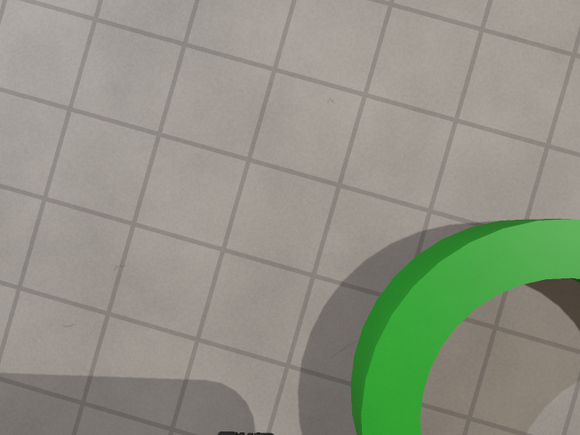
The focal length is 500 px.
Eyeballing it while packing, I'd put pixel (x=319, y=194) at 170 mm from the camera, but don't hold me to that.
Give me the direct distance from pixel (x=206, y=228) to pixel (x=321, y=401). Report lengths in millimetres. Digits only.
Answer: 65
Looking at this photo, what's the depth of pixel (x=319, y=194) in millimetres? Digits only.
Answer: 155
